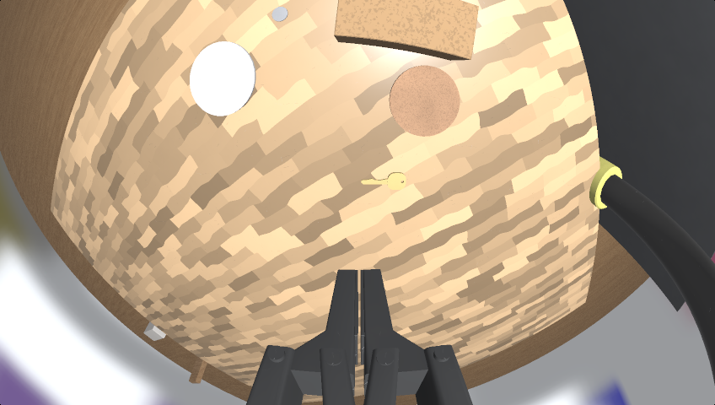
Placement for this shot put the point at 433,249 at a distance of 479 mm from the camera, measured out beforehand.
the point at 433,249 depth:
479 mm
